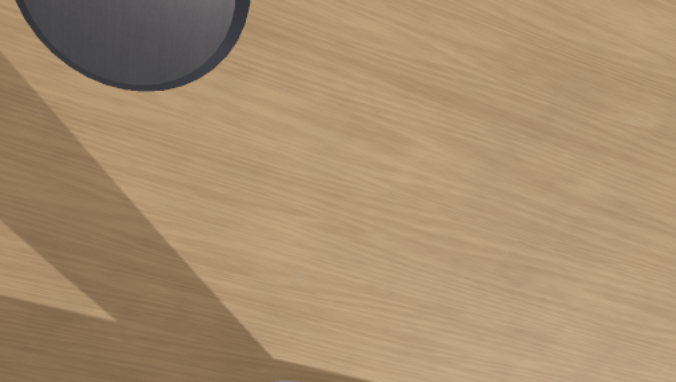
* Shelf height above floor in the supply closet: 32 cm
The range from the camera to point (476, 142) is 35.8 cm.
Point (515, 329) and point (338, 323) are 11.7 cm apart.
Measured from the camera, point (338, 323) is 42.6 cm away.
